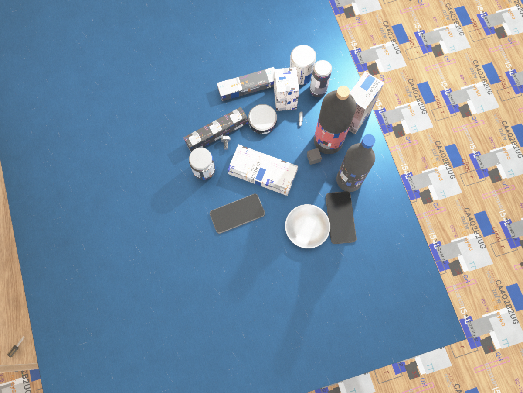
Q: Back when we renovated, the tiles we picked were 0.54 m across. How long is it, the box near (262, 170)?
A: 0.19 m
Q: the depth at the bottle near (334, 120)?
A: 1.32 m
